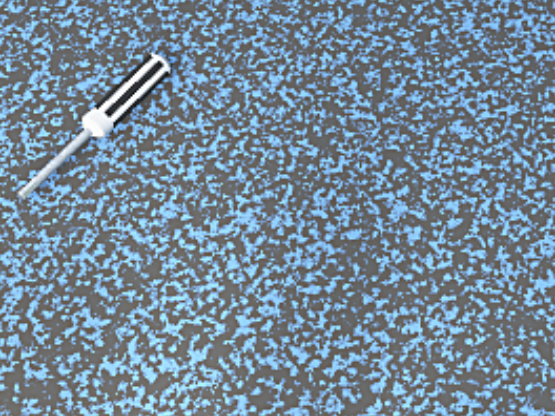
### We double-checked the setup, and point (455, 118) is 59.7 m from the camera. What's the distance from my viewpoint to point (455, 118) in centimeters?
59.7 m can't be right. It looks like about 59.7 cm.

